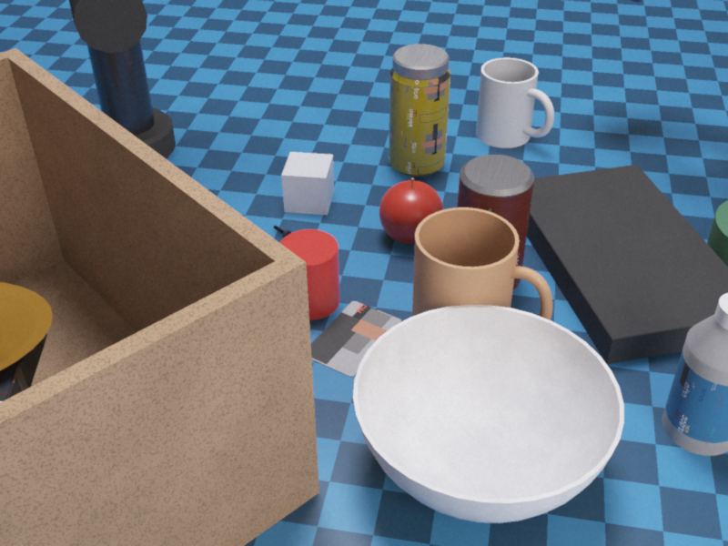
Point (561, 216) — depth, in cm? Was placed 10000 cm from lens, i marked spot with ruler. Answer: About 89 cm, going by the photo. Is 10000 cm a typo?
